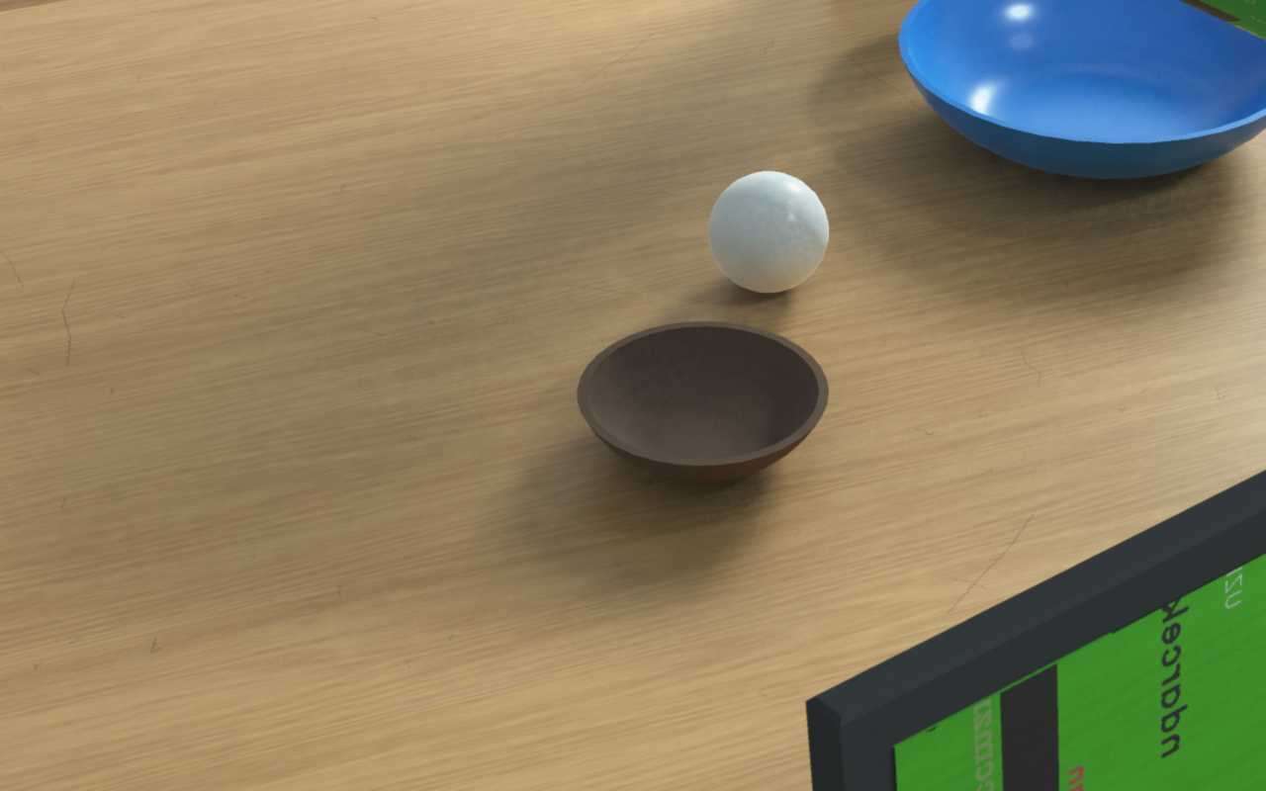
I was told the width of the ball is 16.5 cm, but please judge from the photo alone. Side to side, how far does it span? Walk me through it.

Depth ≈ 80.5 cm
Endpoints: (708, 231), (828, 231)
Span in the image = 828 − 708 = 120 px
Focal length ≈ 2470 px
Real span = depth × span in the image / focal length = 80.5 × 120 / 2470 = 3.9 cm
